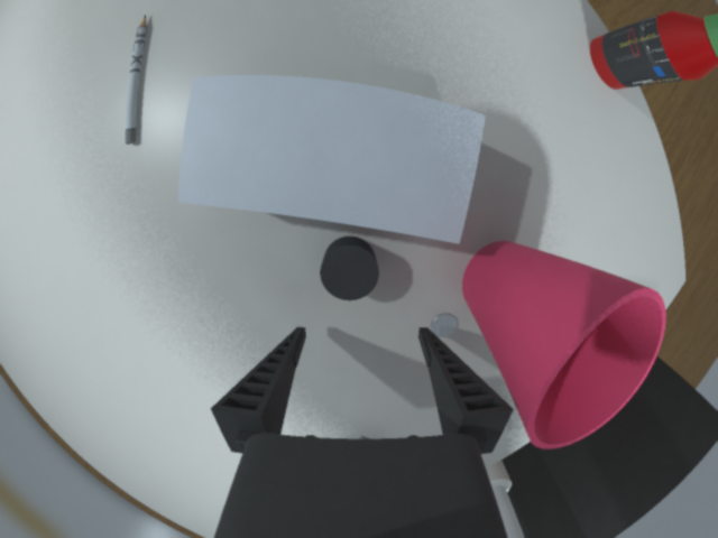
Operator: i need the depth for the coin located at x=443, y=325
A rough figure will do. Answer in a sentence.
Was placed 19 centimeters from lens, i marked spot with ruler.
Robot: The camera is separated from the coin located at x=443, y=325 by 19 centimeters.
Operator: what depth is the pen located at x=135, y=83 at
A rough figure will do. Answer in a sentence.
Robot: The pen located at x=135, y=83 sits 12 centimeters from the camera.
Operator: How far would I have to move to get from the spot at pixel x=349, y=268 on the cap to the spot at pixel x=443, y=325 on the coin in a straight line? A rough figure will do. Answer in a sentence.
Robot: The 3D distance between the spot at pixel x=349, y=268 on the cap and the spot at pixel x=443, y=325 on the coin comes to 8 centimeters.
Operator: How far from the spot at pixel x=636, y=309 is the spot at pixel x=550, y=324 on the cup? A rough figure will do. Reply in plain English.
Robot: Straight-line distance, the spot at pixel x=550, y=324 on the cup to the spot at pixel x=636, y=309: 6 centimeters.
